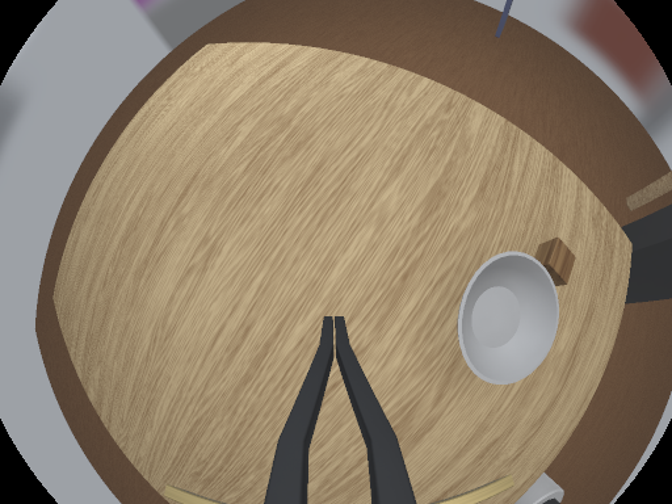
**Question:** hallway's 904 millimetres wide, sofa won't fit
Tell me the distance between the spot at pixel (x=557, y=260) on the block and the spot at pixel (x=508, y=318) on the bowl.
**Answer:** about 67 millimetres

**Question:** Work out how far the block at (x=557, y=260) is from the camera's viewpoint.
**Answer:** about 134 millimetres

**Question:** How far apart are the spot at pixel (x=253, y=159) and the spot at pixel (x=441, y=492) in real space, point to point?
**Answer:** about 403 millimetres

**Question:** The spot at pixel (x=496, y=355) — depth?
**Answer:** about 148 millimetres

